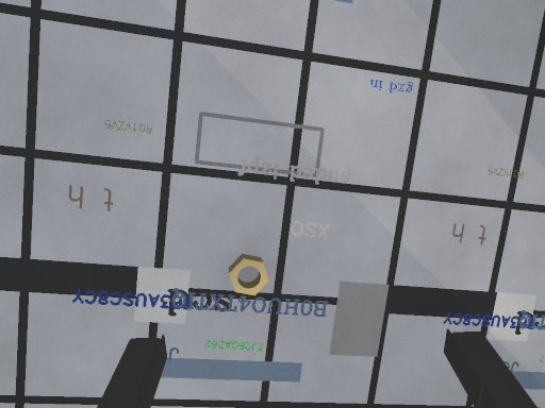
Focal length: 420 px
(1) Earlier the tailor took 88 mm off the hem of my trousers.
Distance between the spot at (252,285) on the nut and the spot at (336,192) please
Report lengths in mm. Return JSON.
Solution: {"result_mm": 58}
